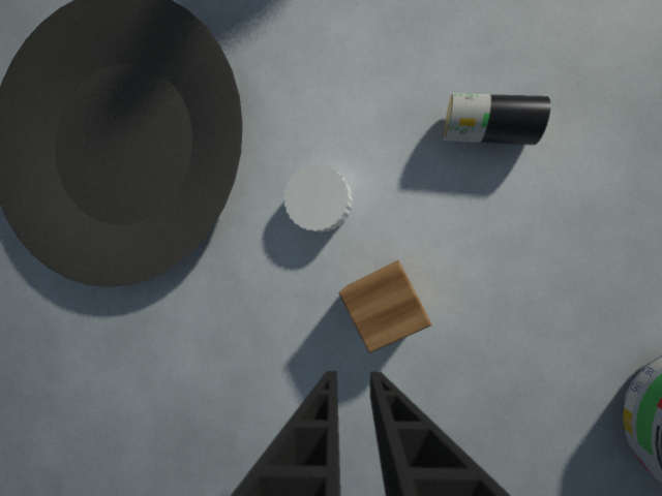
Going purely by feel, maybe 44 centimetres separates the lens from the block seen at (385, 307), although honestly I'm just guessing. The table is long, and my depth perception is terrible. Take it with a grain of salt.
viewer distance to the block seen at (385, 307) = 18 centimetres
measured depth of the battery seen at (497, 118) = 18 centimetres
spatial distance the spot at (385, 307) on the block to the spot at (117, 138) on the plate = 24 centimetres
